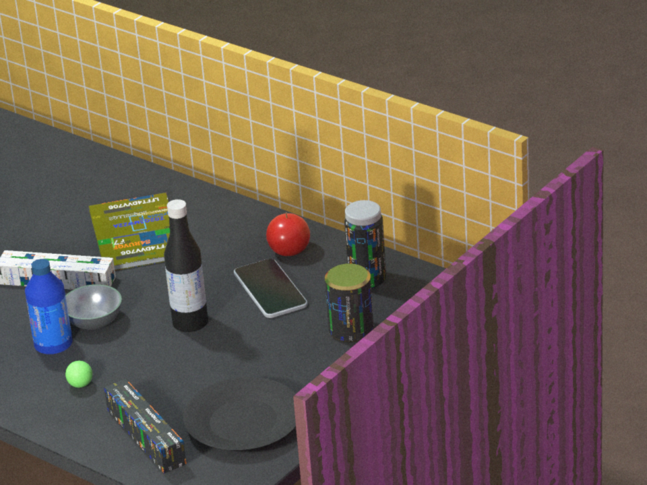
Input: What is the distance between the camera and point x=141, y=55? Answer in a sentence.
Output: It's about 411 cm away.
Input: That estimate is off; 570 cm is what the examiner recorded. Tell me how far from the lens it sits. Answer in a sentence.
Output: It's 570 cm away.
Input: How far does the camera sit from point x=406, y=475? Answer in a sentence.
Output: The camera is 453 cm from point x=406, y=475.
